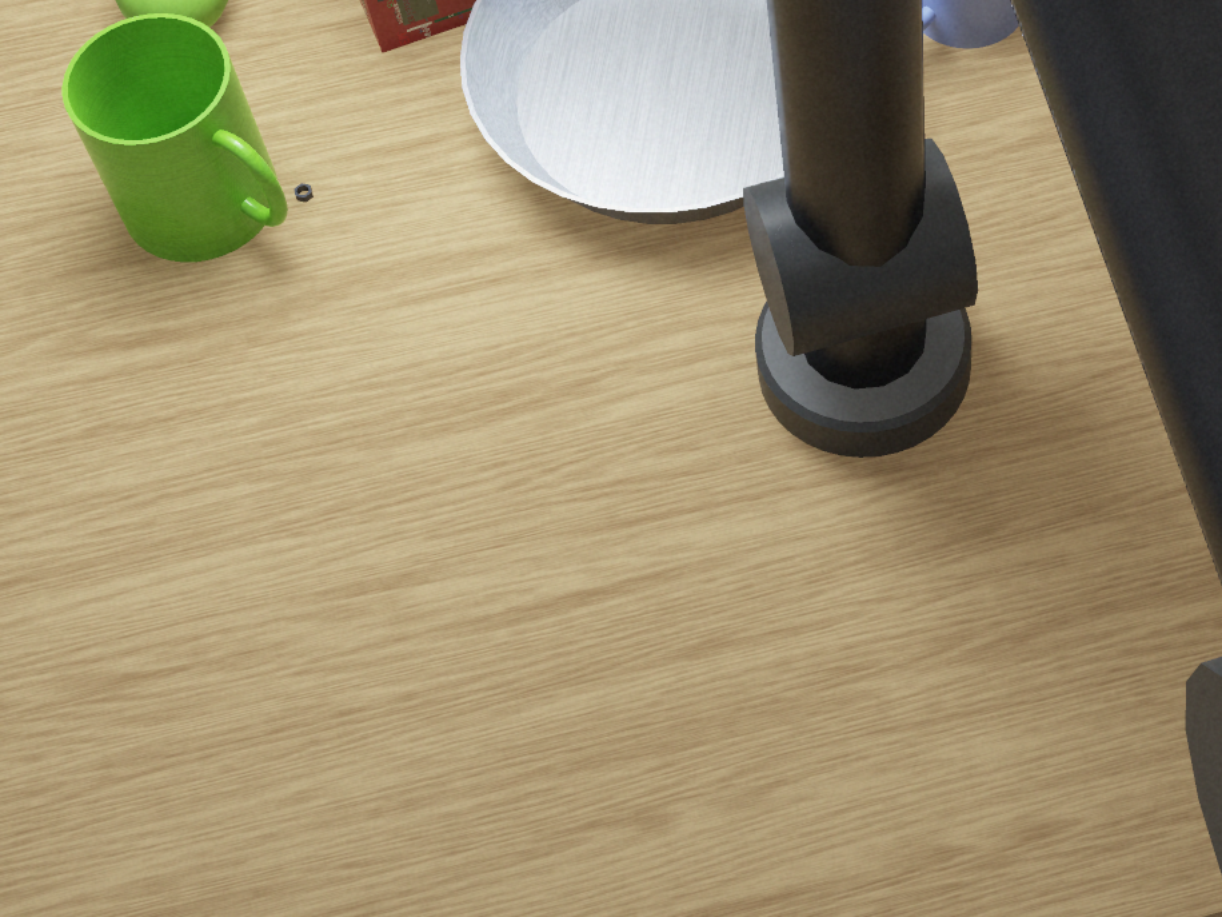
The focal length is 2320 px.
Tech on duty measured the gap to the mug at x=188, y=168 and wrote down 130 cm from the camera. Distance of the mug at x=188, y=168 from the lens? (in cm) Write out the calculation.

Distance from the camera ≈ 130.0 cm, as given
There's nothing to calculate: the depth is 130.0 cm.
